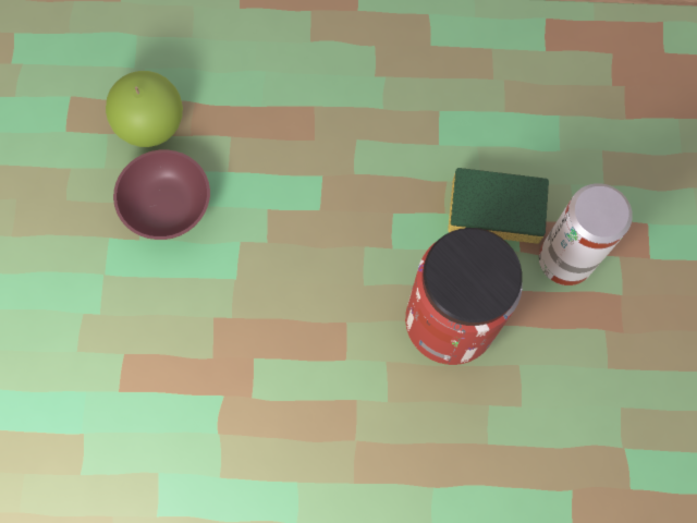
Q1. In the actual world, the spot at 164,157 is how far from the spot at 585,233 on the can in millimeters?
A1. Approximately 400 mm.

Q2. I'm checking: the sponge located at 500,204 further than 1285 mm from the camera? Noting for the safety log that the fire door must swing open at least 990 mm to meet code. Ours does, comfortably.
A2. No.

